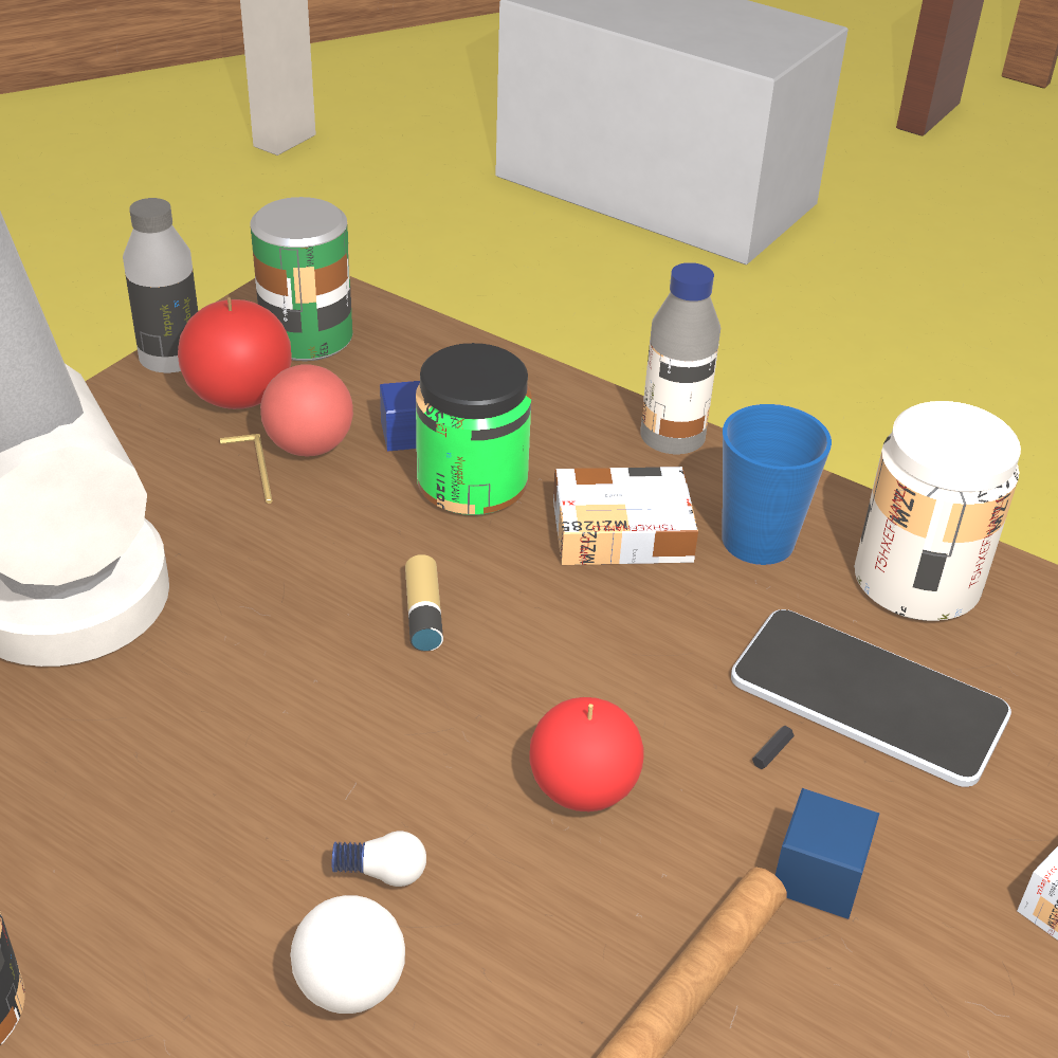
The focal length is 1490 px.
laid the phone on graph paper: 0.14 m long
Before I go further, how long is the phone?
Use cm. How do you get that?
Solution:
Physical span = 14.0 cm (your figure)
So the length is 14.0 cm.
